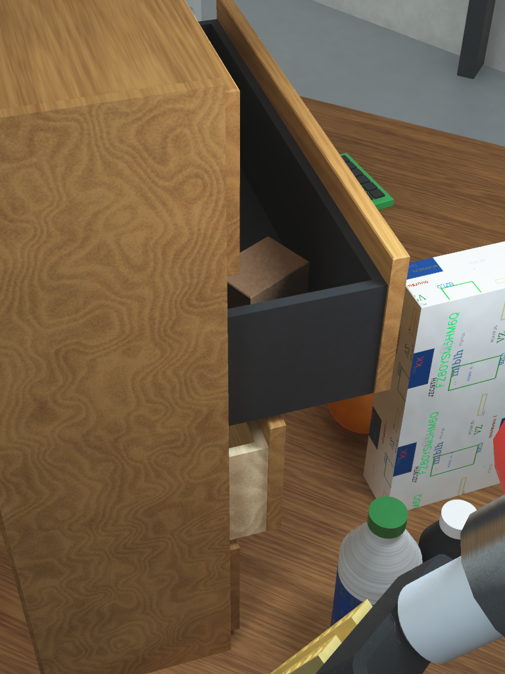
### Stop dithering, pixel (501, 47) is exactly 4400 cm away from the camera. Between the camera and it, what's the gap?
Roughly 346.8 cm. The 4400 cm figure must have the wrong number or unit.

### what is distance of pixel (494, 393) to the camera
89.8 cm.

